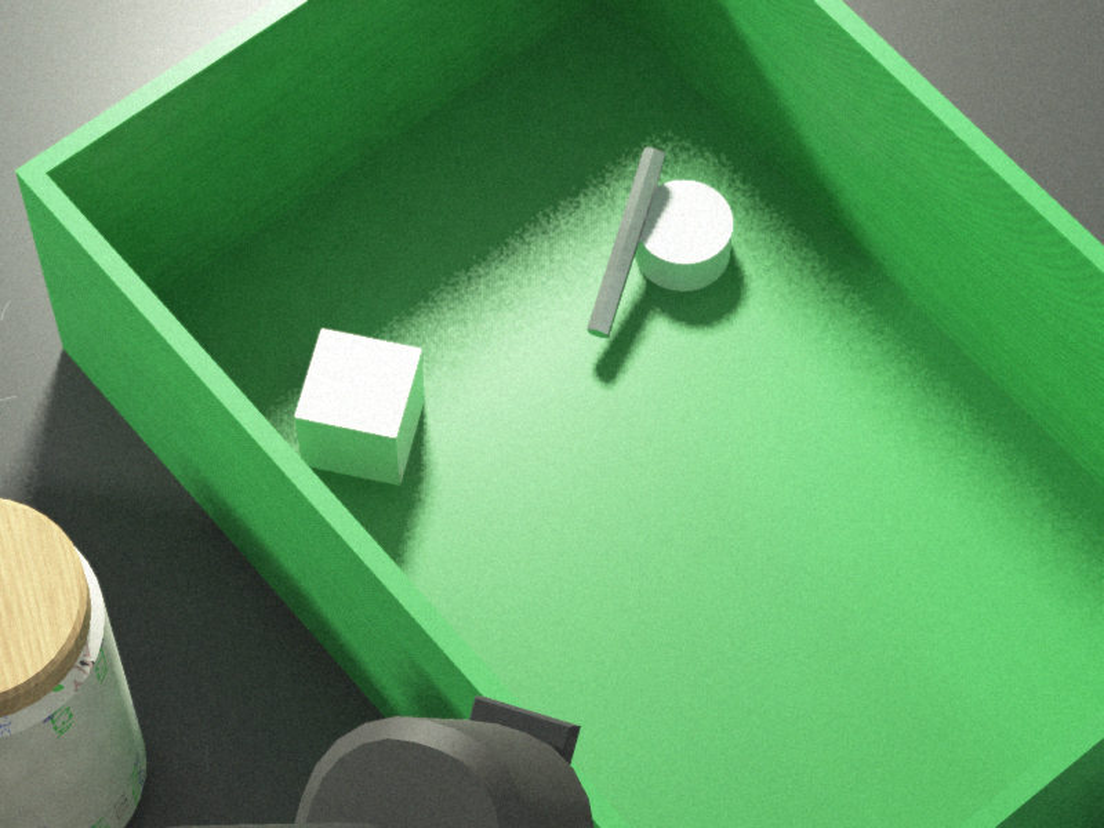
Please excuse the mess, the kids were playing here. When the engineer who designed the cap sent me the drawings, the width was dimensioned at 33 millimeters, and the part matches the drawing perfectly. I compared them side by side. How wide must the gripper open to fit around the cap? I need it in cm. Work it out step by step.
Physical size ≈ 3.3 cm (your figure)
Answer: 3.3 cm
